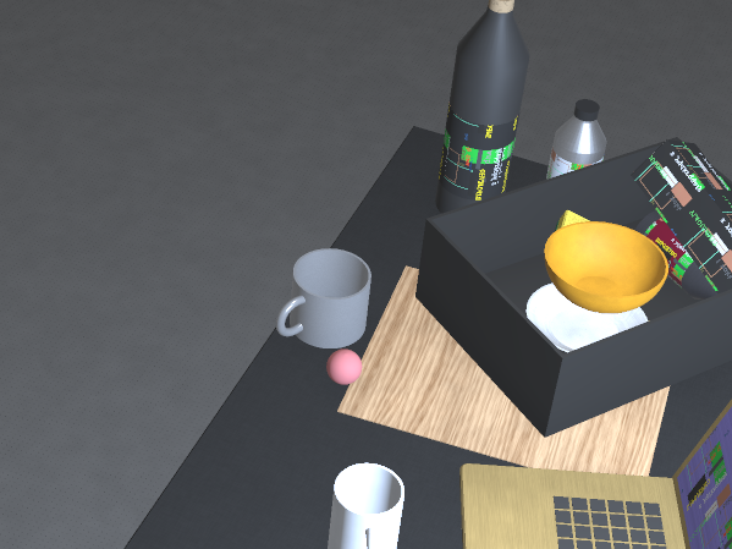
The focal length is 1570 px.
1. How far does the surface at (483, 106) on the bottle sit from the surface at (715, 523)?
Around 0.59 meters, point to point.
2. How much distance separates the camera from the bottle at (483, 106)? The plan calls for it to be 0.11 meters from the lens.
About 1.89 meters.
